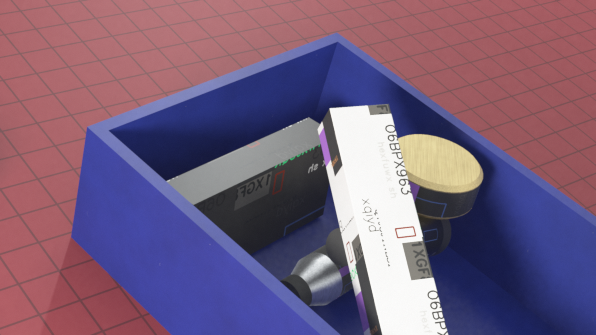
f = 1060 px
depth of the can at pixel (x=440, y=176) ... 88 centimetres
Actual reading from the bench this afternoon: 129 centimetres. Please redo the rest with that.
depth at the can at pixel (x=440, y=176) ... 129 centimetres
